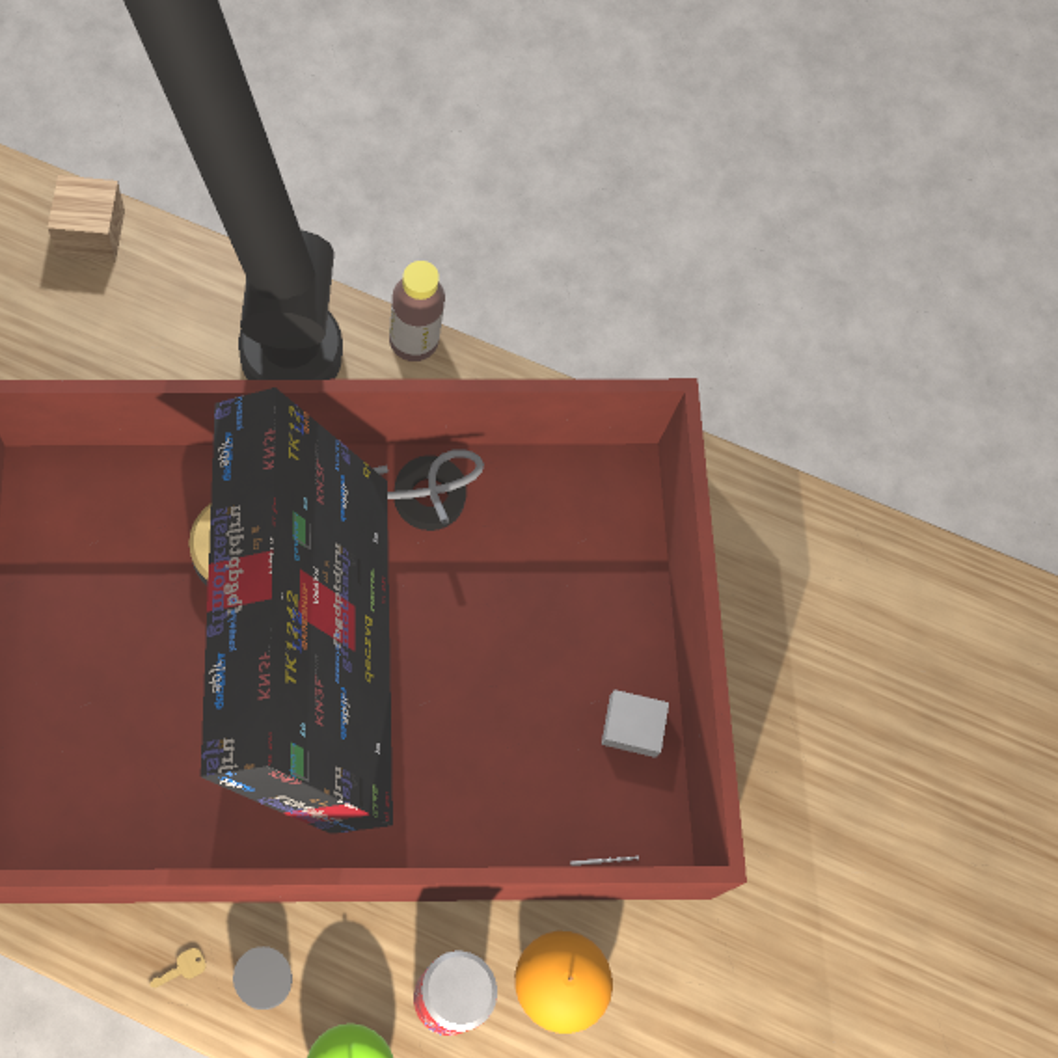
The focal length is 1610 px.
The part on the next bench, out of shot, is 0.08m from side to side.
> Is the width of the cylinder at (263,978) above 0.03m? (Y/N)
Y
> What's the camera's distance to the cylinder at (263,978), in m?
1.23
